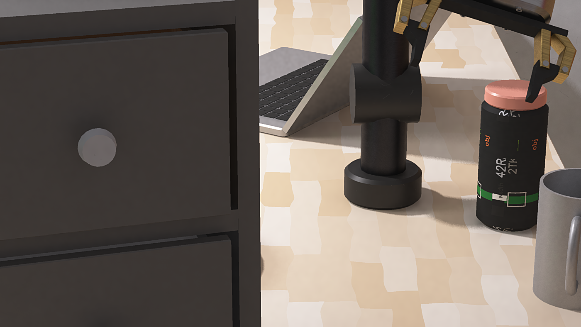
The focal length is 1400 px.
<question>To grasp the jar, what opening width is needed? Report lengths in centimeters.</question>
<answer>7 cm</answer>
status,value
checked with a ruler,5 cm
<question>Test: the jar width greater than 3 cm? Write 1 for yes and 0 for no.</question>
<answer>1</answer>
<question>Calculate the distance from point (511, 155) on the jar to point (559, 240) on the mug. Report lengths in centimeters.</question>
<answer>13 cm</answer>
